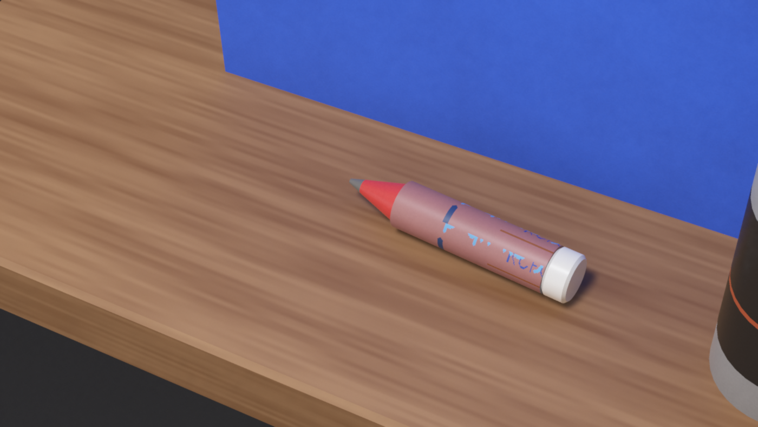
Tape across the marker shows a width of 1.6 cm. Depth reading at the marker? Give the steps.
Real size = 1.6 cm (given)
Opposite edges: (455, 254), (475, 208)
Size in the image = √((475 - 455)² + (254 - 208)²) = 50 px
Focal length ≈ 1340 px
Distance = focal length × real size / size in the image = 1340 × 1.6 / 50 = 42.9 cm
